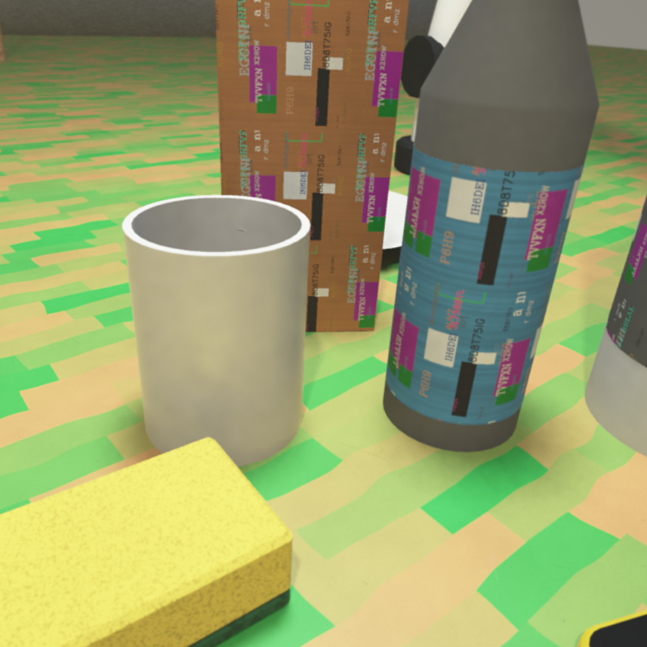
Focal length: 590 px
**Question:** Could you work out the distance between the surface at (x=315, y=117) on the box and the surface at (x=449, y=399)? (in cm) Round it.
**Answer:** 15

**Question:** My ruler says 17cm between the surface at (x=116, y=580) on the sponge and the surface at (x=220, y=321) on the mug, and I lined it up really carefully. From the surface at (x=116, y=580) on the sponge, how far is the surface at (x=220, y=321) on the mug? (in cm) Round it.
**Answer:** 17

